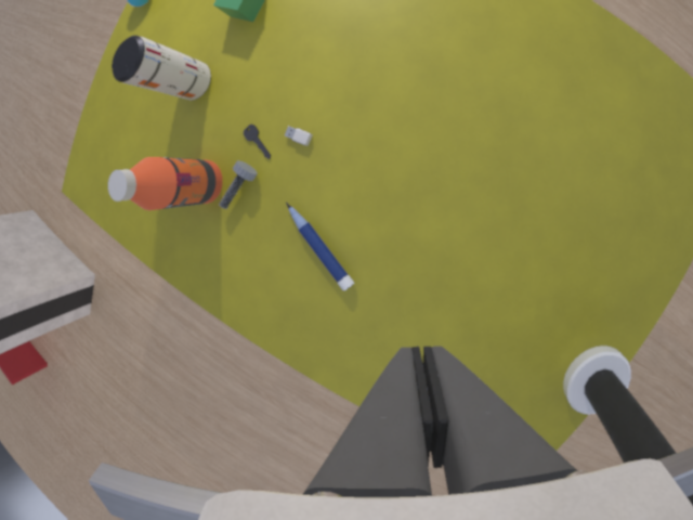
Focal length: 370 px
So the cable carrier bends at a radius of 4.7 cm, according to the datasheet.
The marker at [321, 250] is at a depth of 41 cm.
